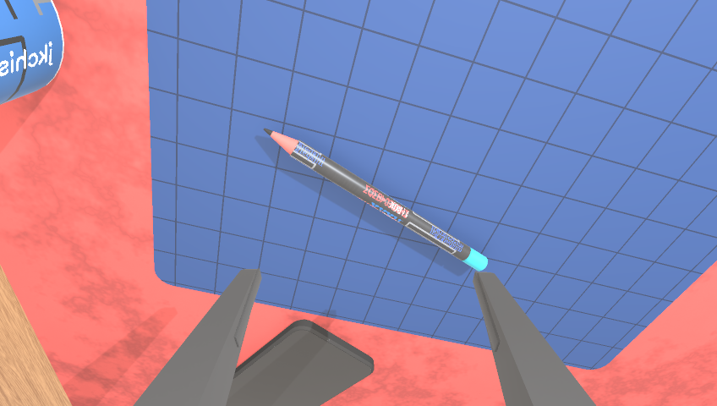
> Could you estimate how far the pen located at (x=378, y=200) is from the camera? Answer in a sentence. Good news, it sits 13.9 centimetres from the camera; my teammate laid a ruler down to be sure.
The answer is 13.9 centimetres.
